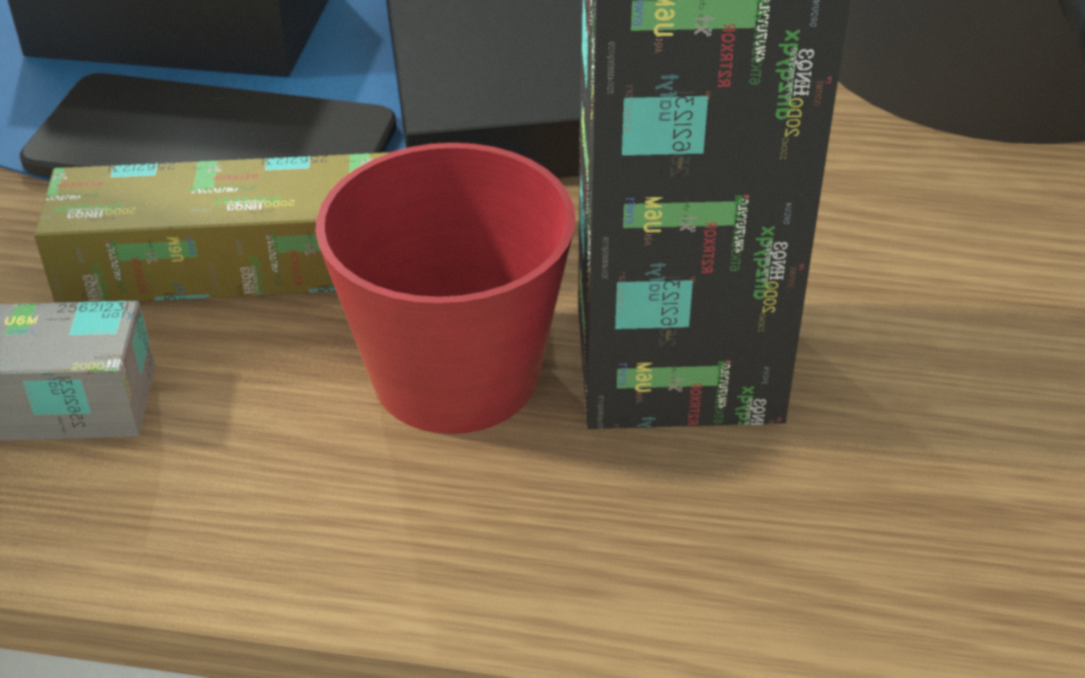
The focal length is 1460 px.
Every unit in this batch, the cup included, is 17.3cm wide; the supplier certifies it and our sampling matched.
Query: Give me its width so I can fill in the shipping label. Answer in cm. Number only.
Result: 17.3
